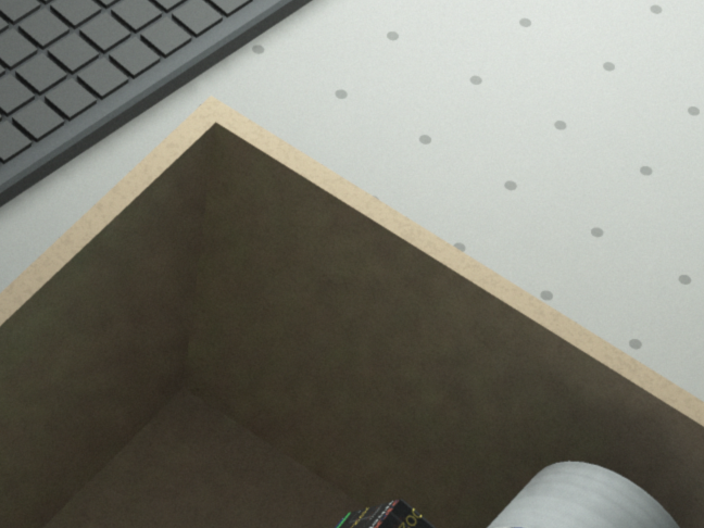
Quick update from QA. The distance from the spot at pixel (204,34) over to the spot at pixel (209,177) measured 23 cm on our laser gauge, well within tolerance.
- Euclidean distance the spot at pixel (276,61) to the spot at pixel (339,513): 25 cm
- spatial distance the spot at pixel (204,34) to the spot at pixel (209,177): 23 cm
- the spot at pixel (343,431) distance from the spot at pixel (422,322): 10 cm
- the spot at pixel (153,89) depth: 176 cm
